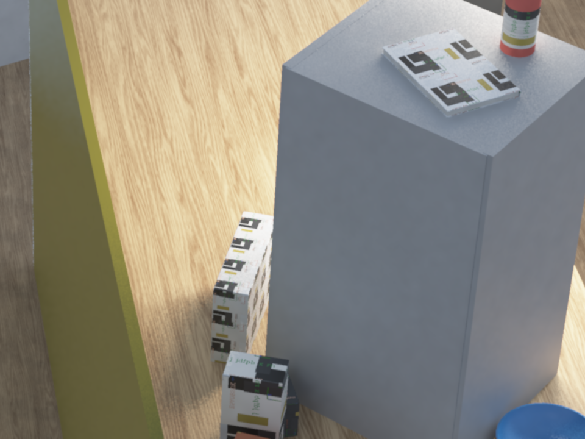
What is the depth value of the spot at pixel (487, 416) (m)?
3.73
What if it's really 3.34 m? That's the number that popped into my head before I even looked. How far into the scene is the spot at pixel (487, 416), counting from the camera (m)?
3.73
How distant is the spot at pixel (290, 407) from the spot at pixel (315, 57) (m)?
0.57
